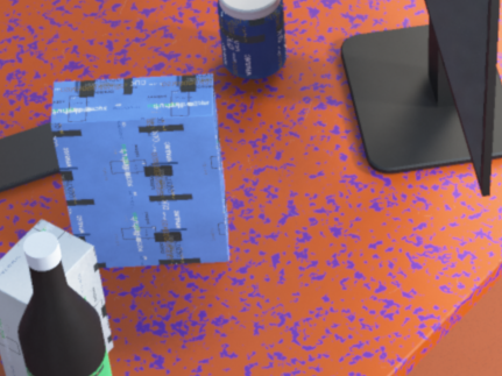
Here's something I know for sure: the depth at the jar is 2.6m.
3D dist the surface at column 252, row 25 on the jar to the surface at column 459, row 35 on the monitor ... 0.41m
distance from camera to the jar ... 2.6m
